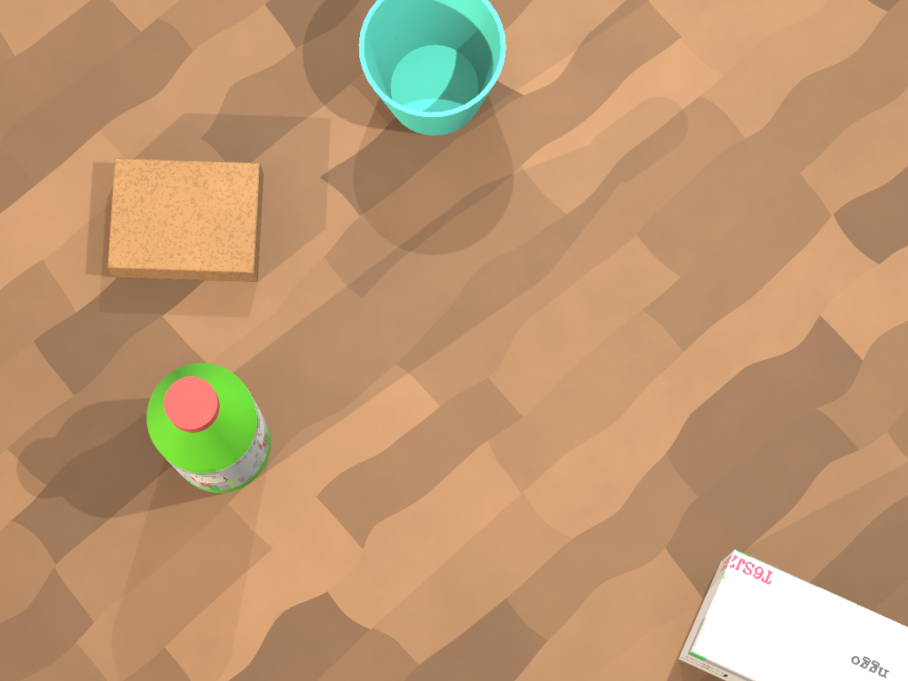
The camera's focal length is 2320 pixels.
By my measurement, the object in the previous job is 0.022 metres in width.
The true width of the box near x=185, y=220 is 0.09 metres.
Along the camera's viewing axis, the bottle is 1.32 metres out.
